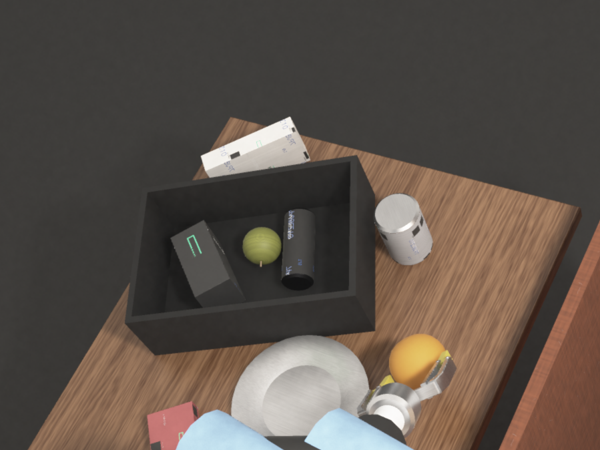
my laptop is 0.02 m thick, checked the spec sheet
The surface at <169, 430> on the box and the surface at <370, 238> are 0.45 m apart.
